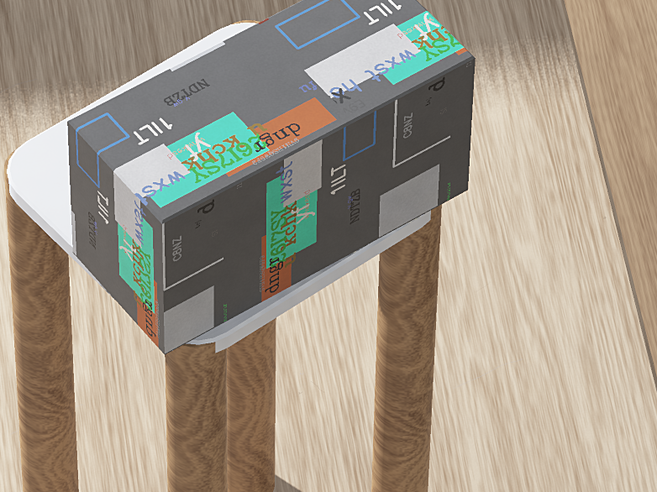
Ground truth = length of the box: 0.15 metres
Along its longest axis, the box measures 0.15 metres.
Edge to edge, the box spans 0.09 metres.
